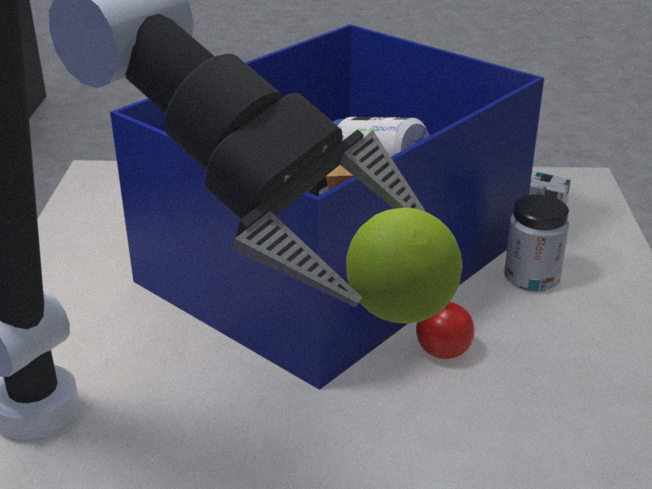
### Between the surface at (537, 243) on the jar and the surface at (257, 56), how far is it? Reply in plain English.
Approximately 116.7 inches.

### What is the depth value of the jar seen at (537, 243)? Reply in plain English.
Estimated at 40.5 inches.

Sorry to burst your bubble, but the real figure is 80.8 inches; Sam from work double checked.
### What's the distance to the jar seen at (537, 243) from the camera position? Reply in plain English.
It's 80.8 inches away.

